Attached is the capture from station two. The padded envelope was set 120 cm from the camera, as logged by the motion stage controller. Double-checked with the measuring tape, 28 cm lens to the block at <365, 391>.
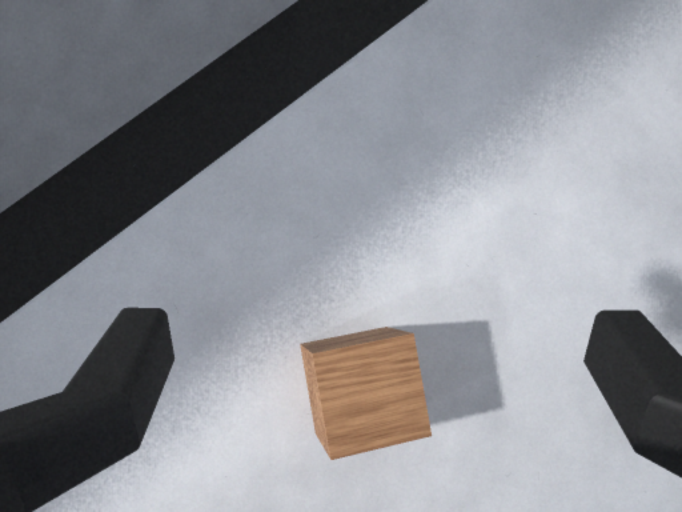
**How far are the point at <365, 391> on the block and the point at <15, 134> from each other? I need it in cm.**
63.4

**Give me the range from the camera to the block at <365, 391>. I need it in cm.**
28

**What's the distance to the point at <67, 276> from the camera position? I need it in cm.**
30.5

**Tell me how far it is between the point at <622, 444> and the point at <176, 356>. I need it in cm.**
27.4

